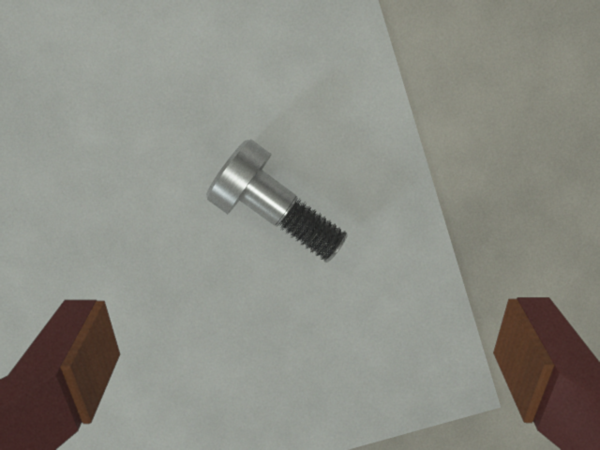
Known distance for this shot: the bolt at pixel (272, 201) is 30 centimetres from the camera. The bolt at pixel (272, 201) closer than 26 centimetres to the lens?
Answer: No
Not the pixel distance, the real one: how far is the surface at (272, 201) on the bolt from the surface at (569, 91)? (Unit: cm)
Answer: 21
